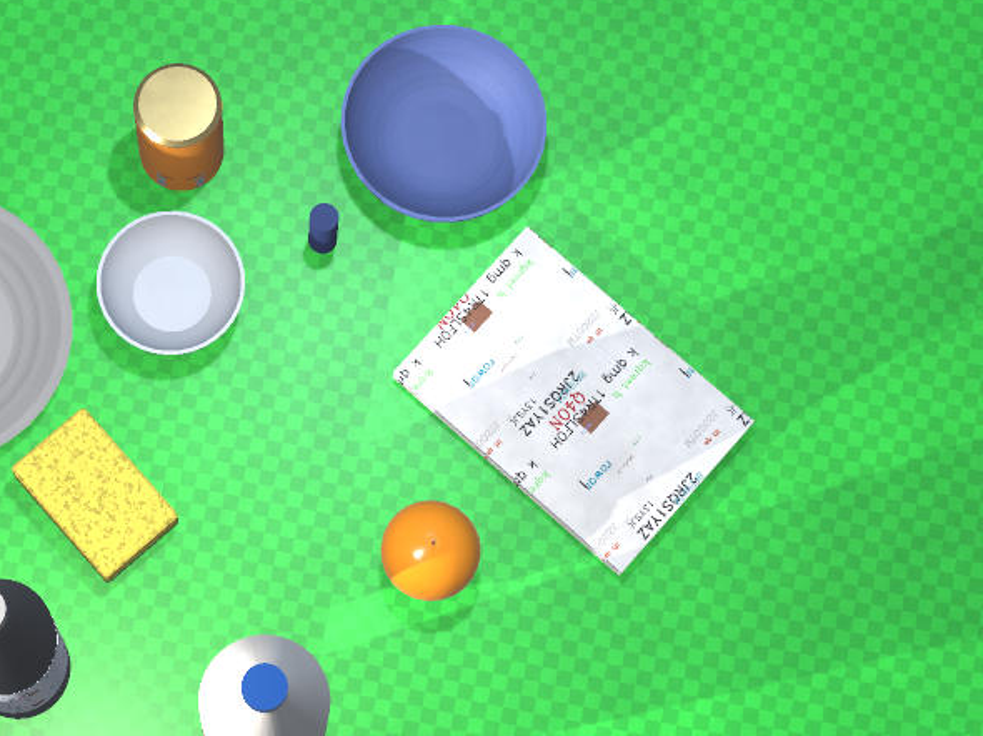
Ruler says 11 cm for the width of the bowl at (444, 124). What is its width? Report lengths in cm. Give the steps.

Actual size = 11.0 cm (your figure)
No estimate is needed, so the answer is 11.0 cm.
